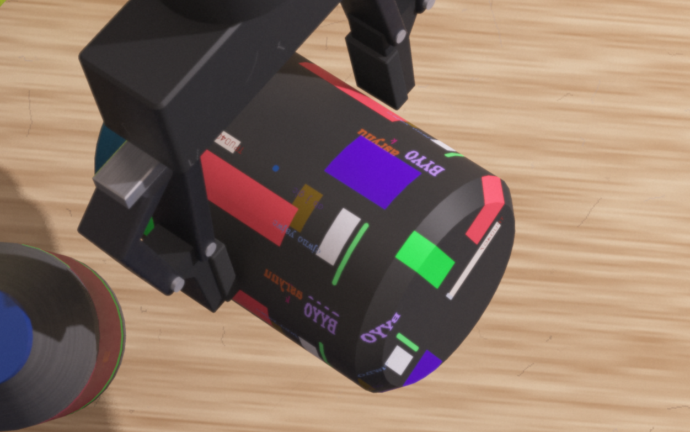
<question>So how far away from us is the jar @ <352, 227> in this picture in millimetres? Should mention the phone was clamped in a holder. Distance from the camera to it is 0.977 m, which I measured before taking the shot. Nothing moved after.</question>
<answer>977 mm</answer>
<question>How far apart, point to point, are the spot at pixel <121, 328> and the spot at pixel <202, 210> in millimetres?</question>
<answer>roughly 191 mm</answer>
